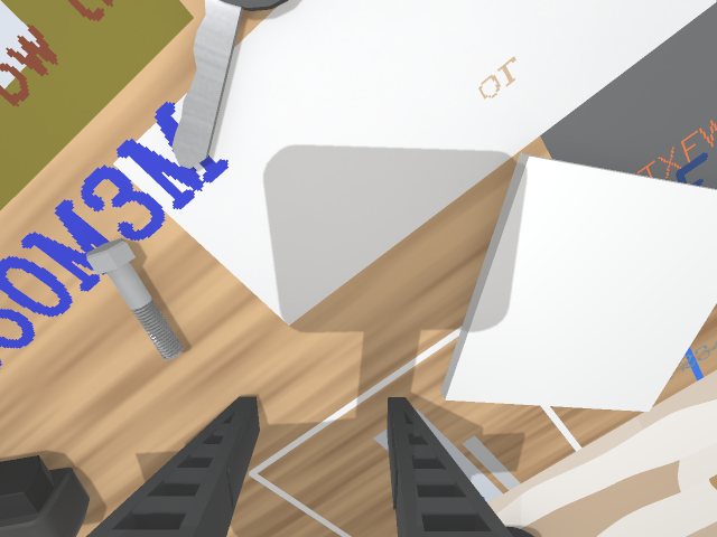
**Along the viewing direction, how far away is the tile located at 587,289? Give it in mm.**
102 millimetres

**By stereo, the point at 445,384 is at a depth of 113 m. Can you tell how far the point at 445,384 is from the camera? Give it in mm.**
113 m can't be right. It looks like about 113 millimetres.

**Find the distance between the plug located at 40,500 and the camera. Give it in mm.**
100 millimetres

